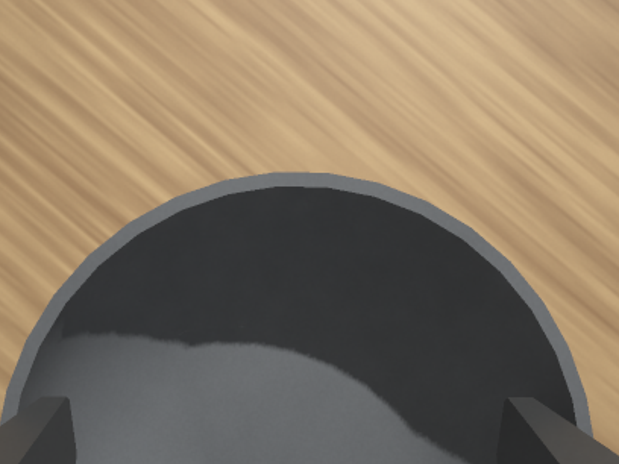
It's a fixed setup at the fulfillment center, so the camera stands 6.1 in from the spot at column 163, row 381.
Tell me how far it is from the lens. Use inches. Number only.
6.1
